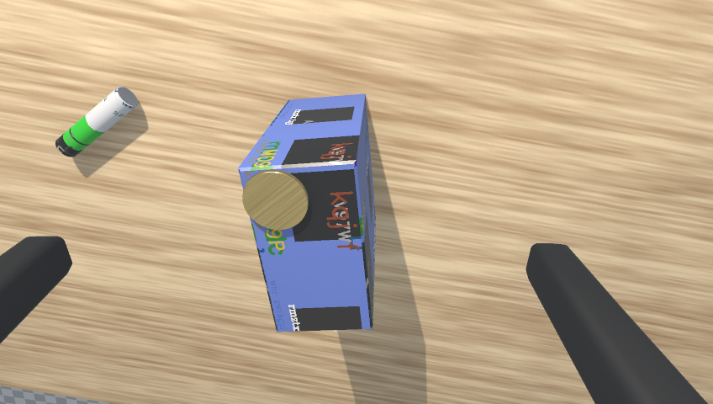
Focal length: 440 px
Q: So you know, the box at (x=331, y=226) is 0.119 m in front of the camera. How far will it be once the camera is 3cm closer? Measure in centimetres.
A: 8.9cm.
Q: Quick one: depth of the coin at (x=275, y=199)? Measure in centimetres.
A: Approximately 11.4cm.
